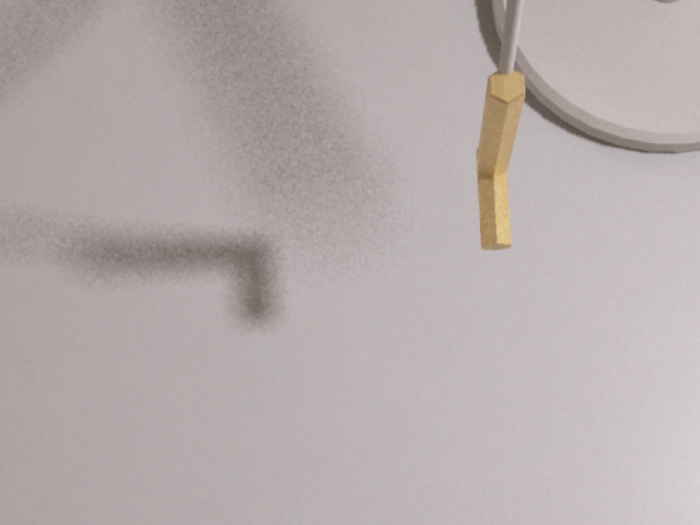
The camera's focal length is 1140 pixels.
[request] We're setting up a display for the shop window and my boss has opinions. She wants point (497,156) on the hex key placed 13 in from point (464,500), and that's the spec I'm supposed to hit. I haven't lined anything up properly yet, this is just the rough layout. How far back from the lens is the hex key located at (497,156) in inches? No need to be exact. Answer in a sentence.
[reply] The hex key located at (497,156) is at a depth of 11 in.
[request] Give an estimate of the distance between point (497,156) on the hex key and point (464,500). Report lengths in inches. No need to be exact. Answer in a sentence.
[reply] Taking depth into account, point (497,156) on the hex key and point (464,500) are 6 in apart.
